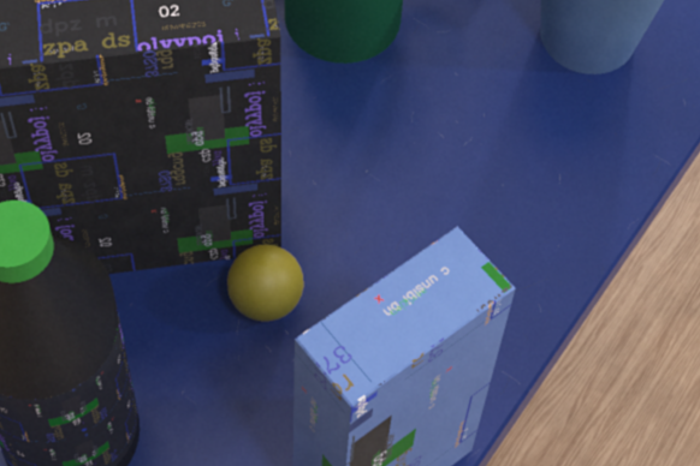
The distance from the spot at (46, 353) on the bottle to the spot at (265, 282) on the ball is 17 cm.
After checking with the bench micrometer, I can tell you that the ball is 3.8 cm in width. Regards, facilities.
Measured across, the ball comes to 3.8 cm.
